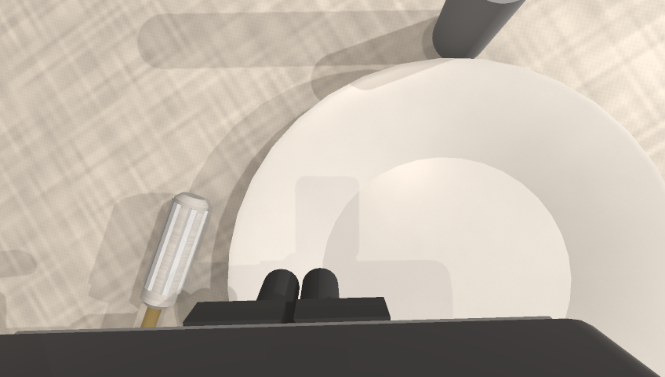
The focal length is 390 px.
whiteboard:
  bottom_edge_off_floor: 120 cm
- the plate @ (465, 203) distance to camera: 20.4 cm
